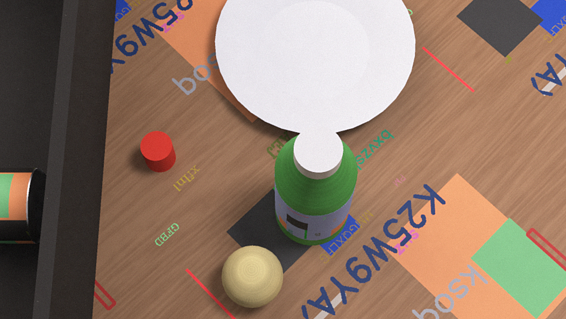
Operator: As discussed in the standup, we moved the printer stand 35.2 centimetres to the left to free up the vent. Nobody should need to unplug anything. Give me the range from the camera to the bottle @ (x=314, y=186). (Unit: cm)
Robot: Roughly 56.5 centimetres.
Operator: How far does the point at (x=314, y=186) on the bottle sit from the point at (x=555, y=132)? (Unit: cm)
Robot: 23.1 centimetres
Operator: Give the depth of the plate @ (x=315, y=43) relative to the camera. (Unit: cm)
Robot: About 71.4 centimetres.
